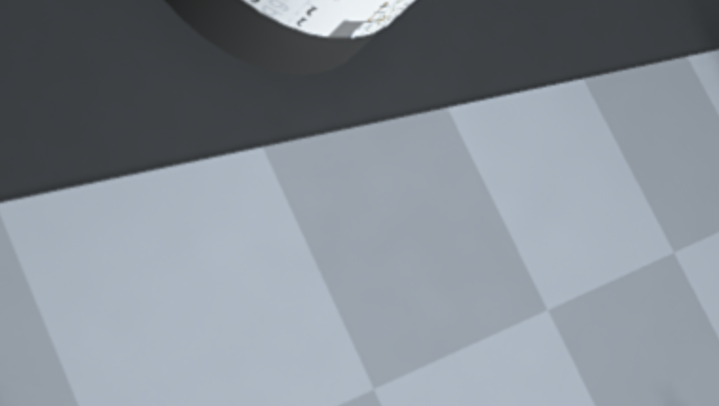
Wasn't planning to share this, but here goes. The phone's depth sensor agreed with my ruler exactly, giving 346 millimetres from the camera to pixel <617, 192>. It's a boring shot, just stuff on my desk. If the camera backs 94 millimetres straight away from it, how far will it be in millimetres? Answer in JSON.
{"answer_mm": 440}
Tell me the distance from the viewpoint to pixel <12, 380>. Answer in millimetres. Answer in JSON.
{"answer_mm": 188}
